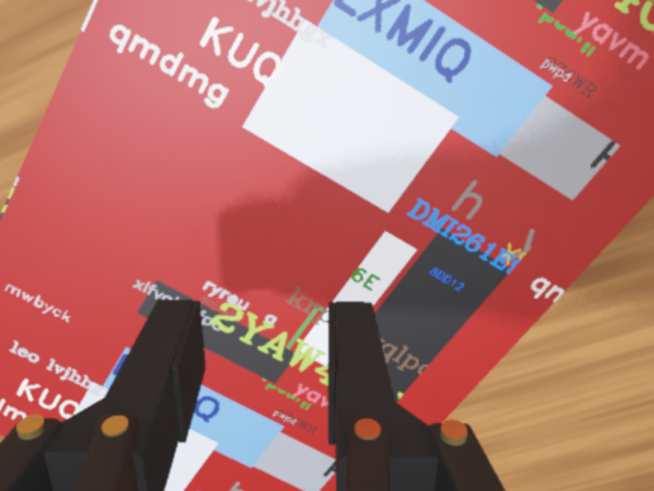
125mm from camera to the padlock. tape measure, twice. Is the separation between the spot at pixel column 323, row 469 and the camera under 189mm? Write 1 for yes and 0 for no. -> 0
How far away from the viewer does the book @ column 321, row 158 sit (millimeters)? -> 170mm
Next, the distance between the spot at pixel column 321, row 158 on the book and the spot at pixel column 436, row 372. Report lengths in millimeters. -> 82mm
